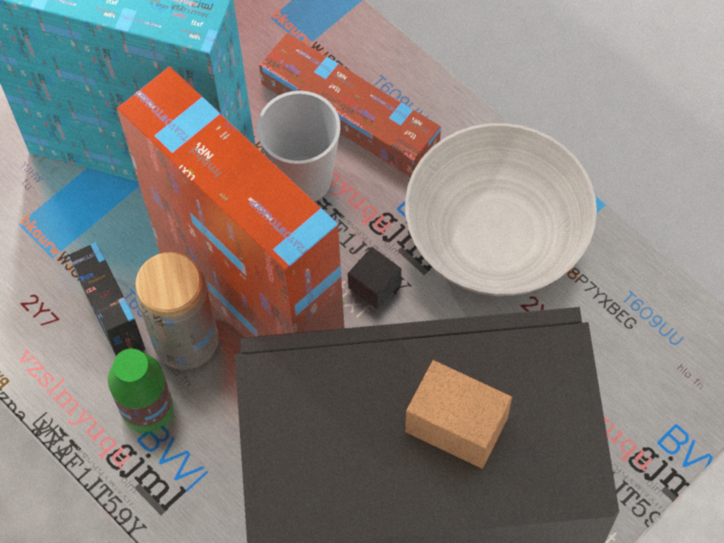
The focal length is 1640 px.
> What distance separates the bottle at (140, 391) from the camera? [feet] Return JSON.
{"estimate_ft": 4.6}
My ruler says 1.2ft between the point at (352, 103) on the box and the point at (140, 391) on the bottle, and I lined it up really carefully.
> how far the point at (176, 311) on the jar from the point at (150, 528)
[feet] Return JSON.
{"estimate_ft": 0.7}
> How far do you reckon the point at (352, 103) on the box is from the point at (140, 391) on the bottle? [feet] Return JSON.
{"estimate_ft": 1.2}
